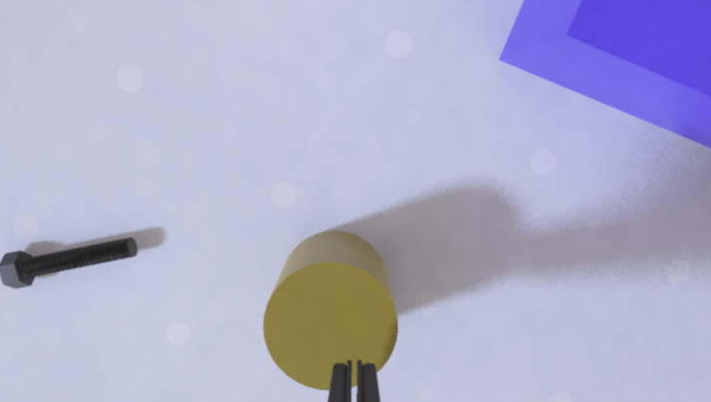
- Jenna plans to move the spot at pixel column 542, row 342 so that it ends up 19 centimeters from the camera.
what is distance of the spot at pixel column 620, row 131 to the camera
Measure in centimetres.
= 13.8
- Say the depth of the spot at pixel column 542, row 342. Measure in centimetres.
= 14.6
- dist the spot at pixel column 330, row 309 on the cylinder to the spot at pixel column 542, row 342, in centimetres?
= 6.5
